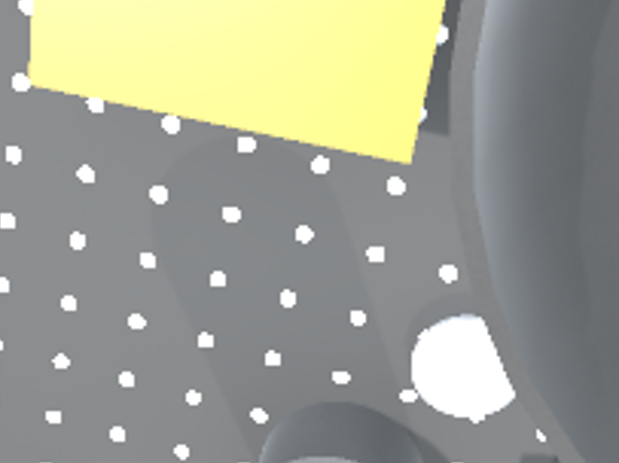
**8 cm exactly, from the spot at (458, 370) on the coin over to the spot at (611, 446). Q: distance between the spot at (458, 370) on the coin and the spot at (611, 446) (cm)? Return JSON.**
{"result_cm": 8}

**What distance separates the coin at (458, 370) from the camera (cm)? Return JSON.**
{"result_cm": 27.2}

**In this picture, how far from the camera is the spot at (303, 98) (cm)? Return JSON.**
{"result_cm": 21.9}

